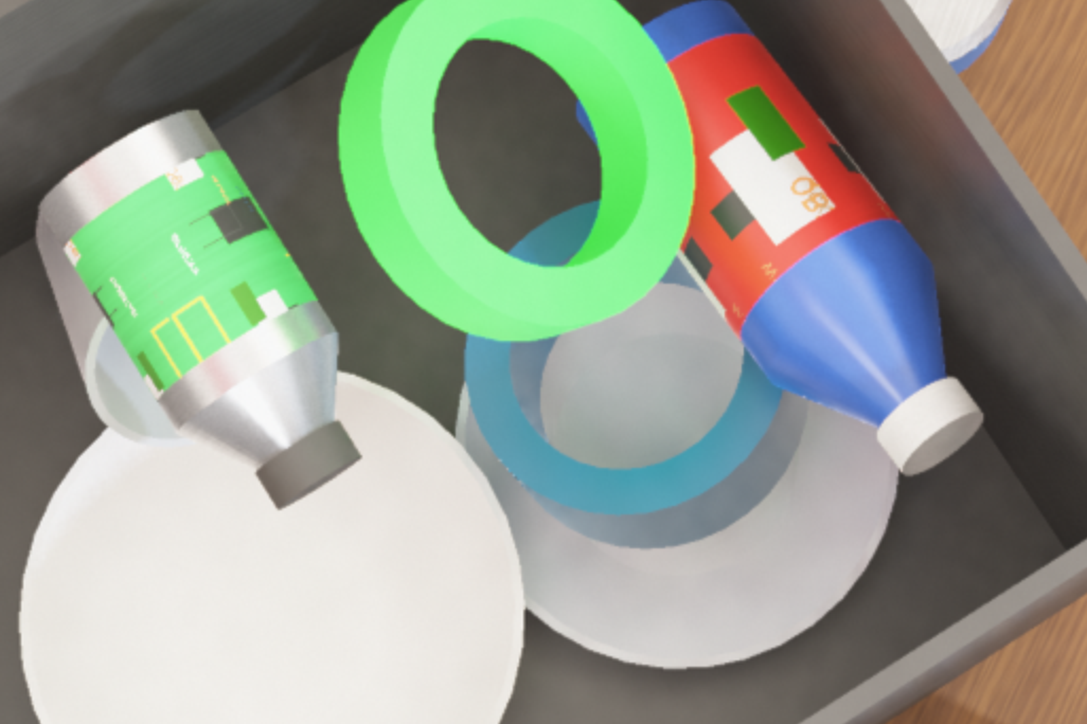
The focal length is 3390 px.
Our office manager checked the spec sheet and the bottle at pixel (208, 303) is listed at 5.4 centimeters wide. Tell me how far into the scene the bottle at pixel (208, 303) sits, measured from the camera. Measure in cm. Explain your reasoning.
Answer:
Real size = 5.4 cm (as stated)
Edges: (137, 365), (295, 267)
Size in pixels = √((295 - 137)² + (365 - 267)²) = 186 px
Depth = focal length × real size / size in pixels = 3390 × 5.4 / 186 = 98.4 cm
